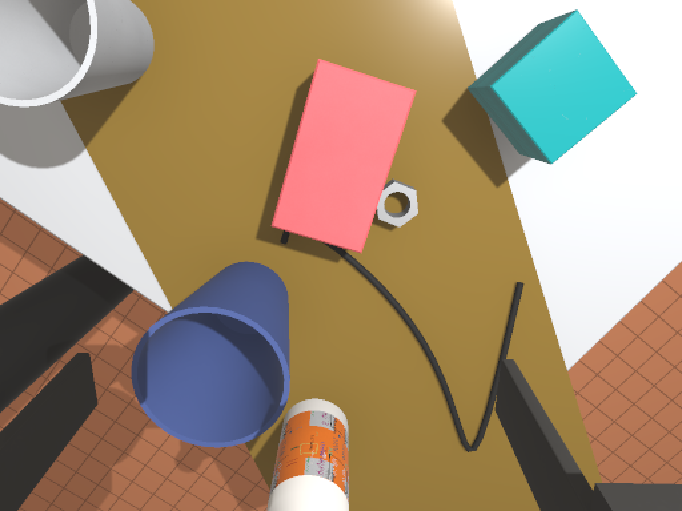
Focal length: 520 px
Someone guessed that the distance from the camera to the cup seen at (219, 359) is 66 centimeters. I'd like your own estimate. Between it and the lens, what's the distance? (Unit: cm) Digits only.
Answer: 33.2
